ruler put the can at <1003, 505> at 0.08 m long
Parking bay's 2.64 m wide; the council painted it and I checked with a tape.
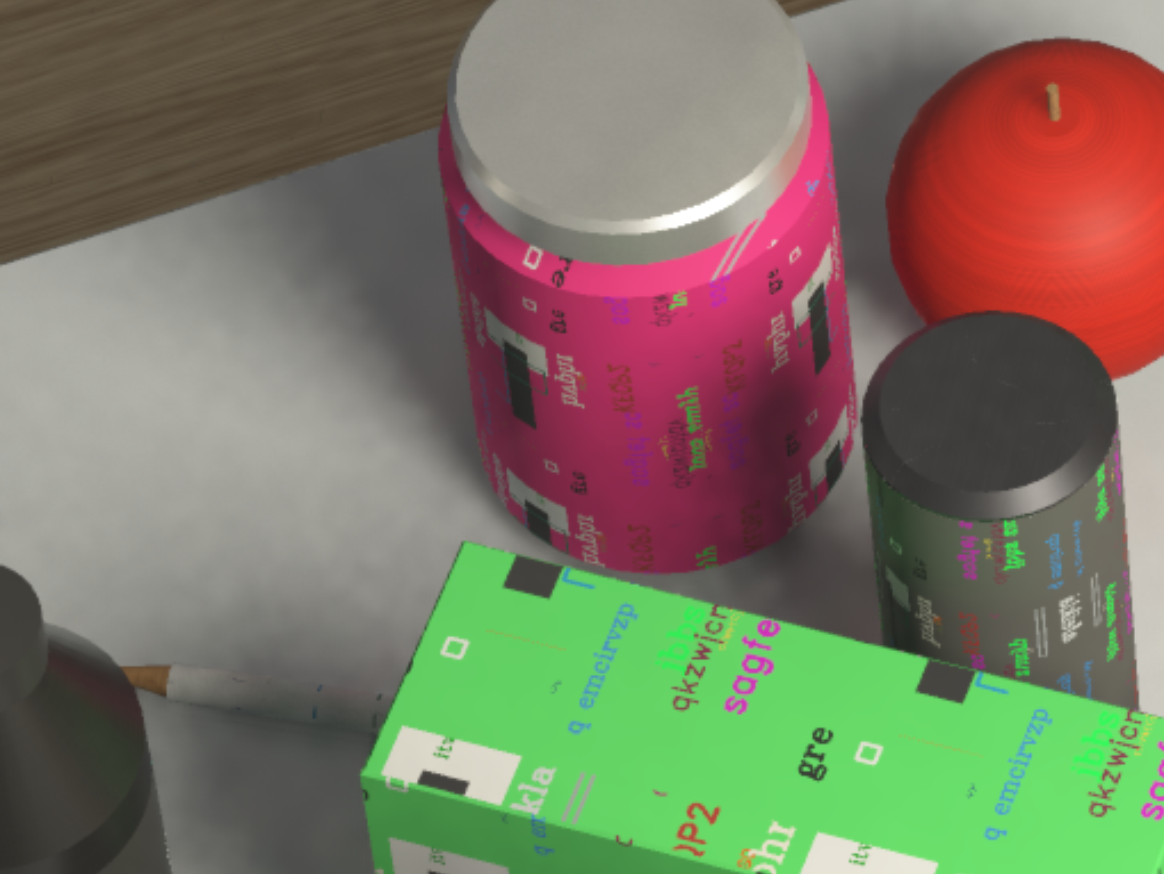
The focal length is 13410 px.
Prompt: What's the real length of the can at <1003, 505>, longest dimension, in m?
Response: 0.08 m

